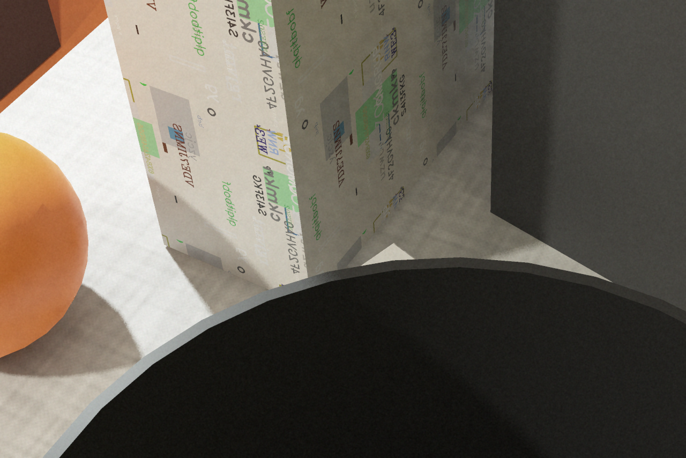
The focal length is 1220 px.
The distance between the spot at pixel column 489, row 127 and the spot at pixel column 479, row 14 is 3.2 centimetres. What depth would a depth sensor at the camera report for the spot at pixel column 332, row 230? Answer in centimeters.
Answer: 28.2
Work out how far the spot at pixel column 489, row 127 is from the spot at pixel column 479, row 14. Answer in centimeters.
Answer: 3.2
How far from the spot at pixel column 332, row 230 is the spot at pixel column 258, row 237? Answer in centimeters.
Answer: 1.7
